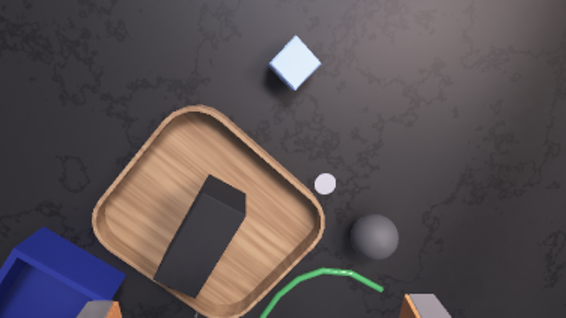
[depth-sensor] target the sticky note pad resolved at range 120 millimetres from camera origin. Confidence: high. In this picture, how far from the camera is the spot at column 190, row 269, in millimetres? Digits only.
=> 248
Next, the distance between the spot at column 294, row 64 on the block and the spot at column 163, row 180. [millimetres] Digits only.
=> 142
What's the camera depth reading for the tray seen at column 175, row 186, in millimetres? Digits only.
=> 285
